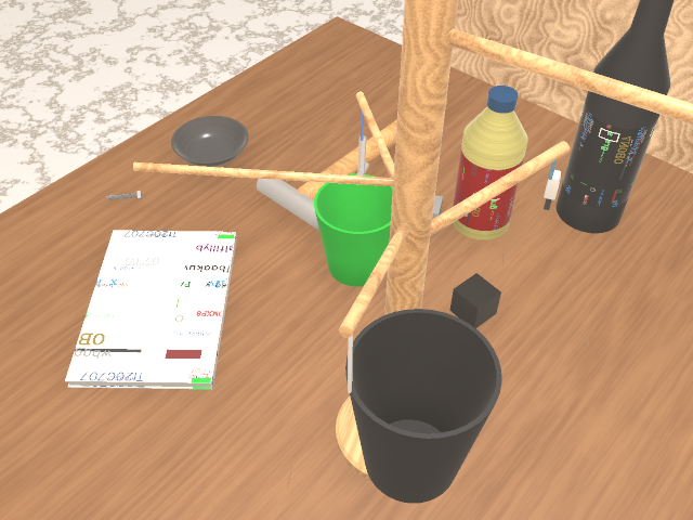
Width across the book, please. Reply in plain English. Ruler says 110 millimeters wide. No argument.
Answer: That's given as 110 millimeters.
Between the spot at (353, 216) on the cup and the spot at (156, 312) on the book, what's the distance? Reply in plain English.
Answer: I get 179 millimeters.
